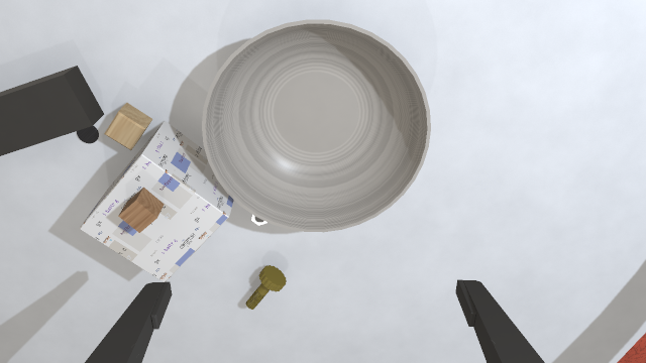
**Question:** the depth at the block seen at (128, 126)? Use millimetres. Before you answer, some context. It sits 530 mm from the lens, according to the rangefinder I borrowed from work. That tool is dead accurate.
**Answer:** 530 mm

